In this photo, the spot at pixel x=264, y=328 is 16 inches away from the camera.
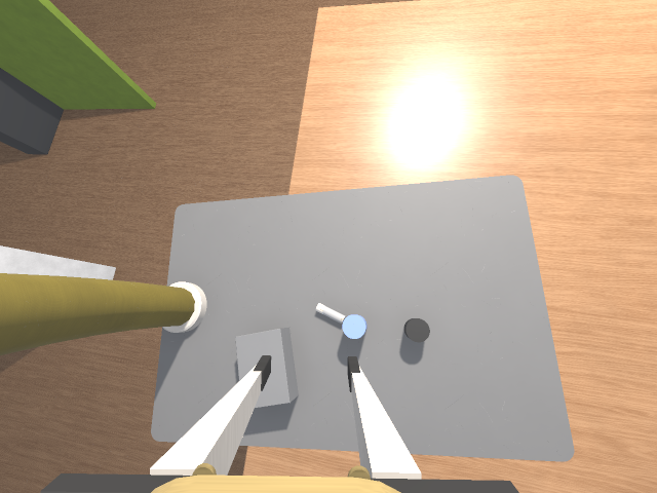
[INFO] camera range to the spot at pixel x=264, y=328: 16 inches
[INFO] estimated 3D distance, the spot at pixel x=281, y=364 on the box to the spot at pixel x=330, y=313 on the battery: 3 inches
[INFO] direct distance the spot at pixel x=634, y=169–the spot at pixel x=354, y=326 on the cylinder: 16 inches
